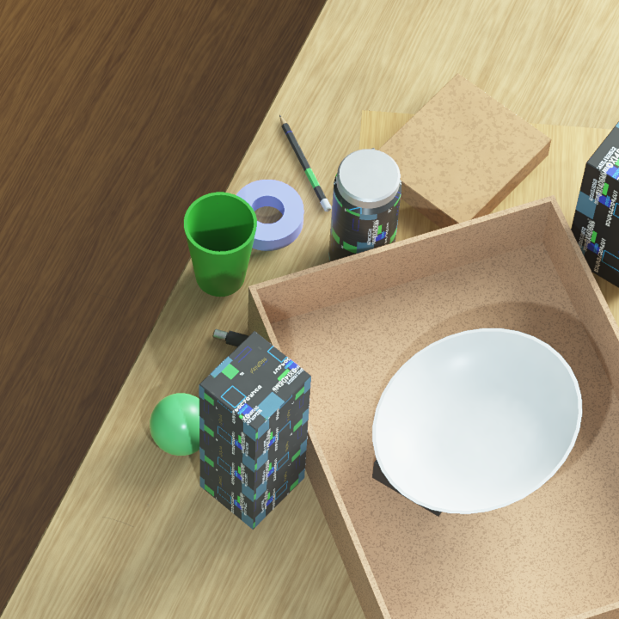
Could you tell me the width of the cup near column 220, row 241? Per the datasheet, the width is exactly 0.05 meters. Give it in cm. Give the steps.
Physical size = 5.0 cm (from the question)
There's nothing to calculate: the width is 5.0 cm.
